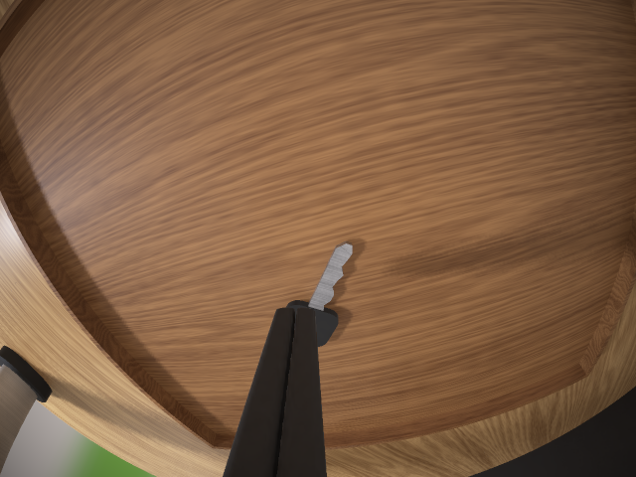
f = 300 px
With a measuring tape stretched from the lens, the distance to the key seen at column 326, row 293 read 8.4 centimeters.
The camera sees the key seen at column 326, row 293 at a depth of 8.4 centimeters.
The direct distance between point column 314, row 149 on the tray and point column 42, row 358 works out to 25 centimeters.
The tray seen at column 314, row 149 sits 6.5 centimeters from the camera.
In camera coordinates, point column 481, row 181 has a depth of 6.7 centimeters.
